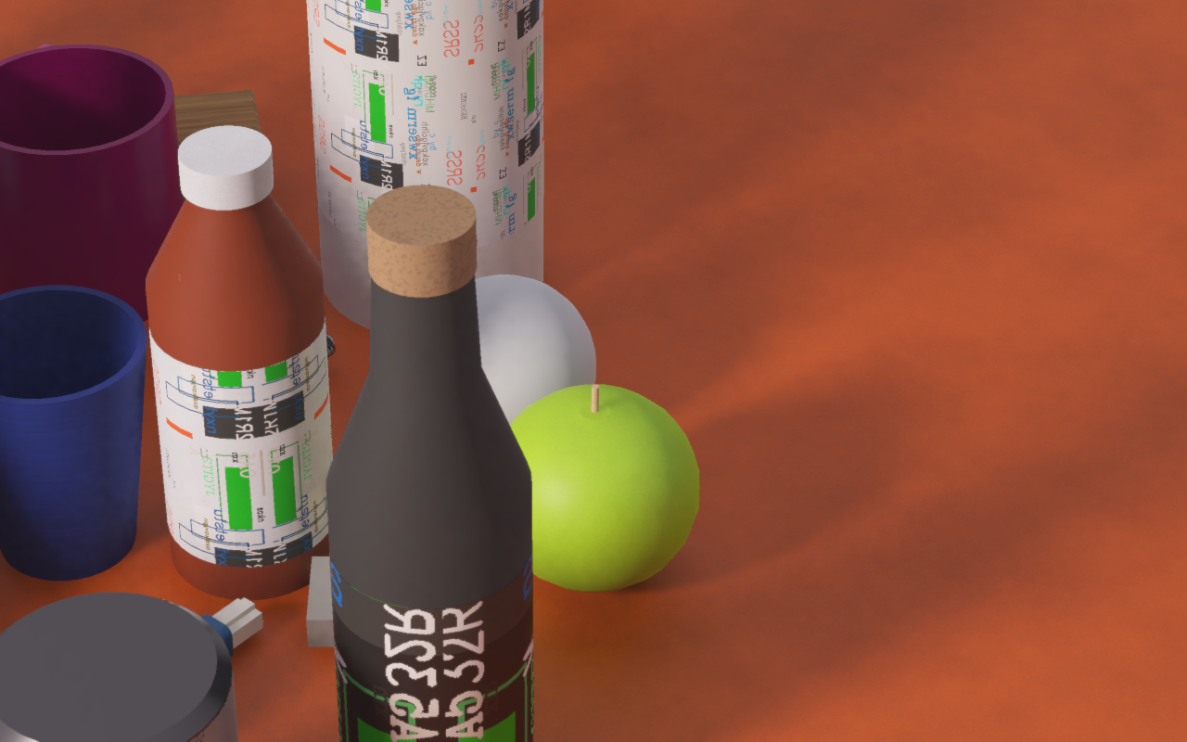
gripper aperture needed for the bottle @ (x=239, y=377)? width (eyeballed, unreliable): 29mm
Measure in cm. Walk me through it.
Depth: about 102.4 cm
Edges: (153, 368), (326, 357)
Span in pixels = sqrt((326 - 153)^2 + (368 - 357)^2) = 173 px
Focal length: about 3080 px
True span = depth * span in pixels / focal length = 102.4 * 173 / 3080 = 5.8 cm
